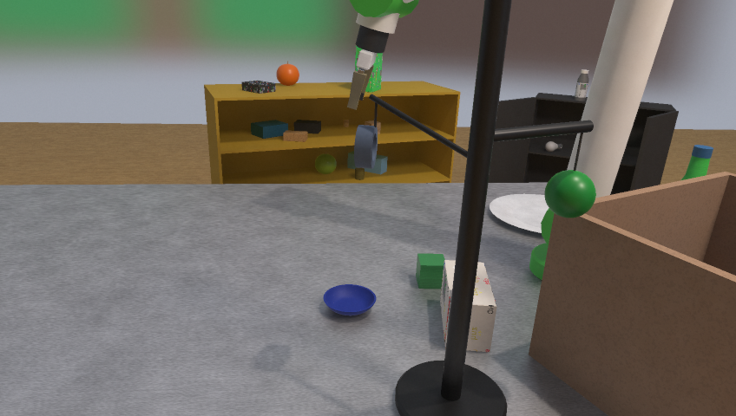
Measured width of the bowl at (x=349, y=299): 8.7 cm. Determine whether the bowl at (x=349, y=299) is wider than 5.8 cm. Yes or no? yes
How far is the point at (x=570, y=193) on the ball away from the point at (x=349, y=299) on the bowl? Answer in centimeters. 43.9 cm
